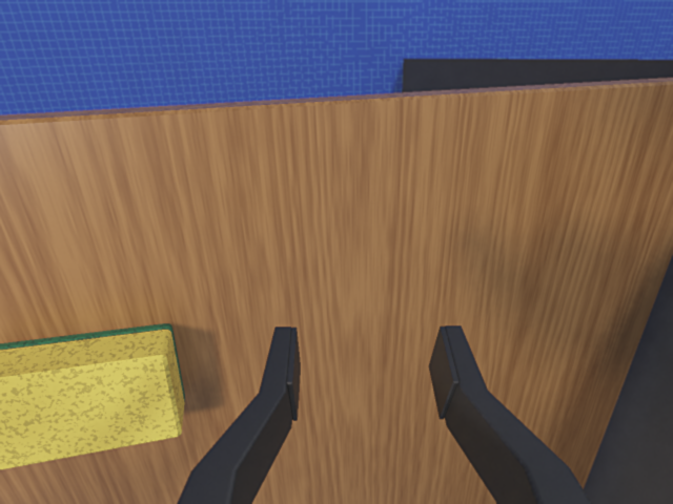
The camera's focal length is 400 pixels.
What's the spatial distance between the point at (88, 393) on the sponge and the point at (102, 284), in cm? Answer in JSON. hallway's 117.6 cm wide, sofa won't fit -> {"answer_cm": 6.2}
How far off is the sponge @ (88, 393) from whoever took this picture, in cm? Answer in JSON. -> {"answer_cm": 22.7}
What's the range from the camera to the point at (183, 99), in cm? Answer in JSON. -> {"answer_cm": 83.7}
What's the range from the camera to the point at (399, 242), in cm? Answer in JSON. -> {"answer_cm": 27.9}
